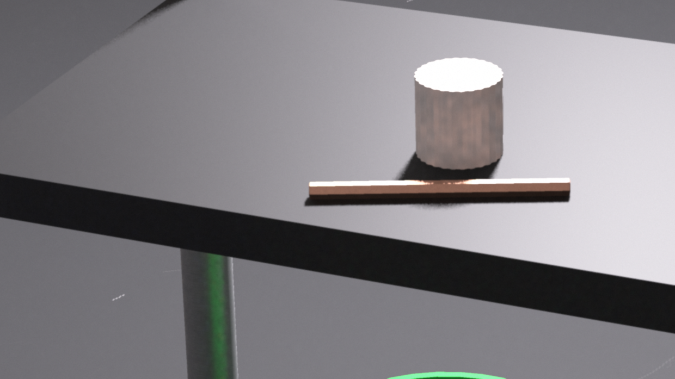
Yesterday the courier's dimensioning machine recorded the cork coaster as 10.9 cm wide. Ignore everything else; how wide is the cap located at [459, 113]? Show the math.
Depth ~ 83.6 cm
Edges: (415, 114), (502, 113)
Size in pixels = sqrt((502 - 415)**2 + (114 - 113)**2) = 87 px
Focal length ~ 2820 px
Physical size = depth * size in pixels / focal length = 83.6 * 87 / 2820 = 2.6 cm
